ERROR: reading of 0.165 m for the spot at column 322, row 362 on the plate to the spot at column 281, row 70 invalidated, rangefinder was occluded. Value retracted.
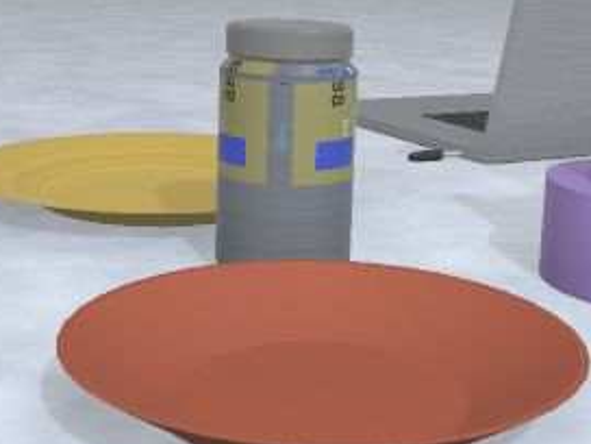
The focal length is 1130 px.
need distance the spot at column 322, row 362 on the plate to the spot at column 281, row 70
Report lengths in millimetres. 135 millimetres.
